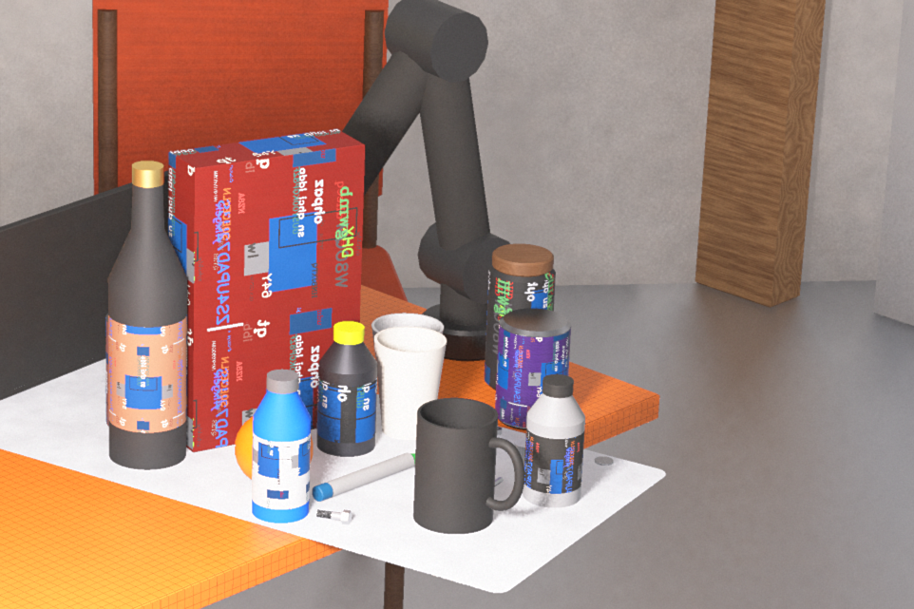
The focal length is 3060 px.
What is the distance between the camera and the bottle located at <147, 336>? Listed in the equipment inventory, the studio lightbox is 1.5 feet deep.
about 9.7 feet
